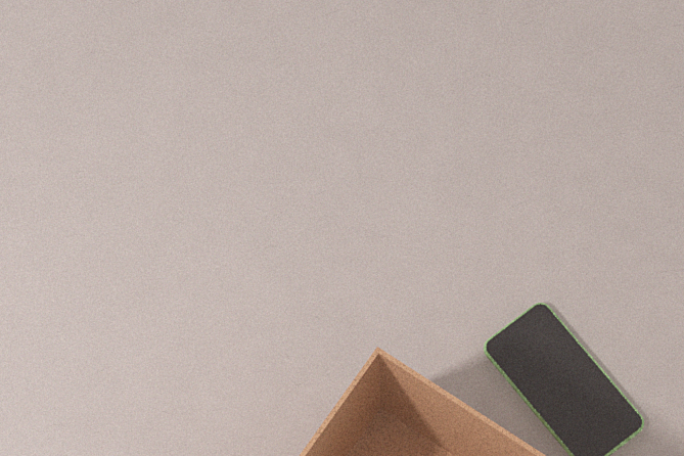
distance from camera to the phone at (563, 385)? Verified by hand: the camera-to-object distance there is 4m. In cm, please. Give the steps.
Distance from the camera ≈ 400.0 cm, as given
Answer: 400.0 cm
